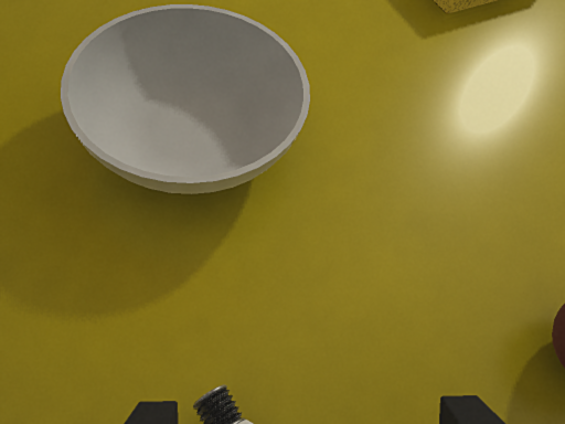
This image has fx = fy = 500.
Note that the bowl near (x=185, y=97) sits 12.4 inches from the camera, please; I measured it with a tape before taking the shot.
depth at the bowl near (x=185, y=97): 12.4 inches
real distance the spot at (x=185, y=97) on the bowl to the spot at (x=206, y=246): 4.1 inches
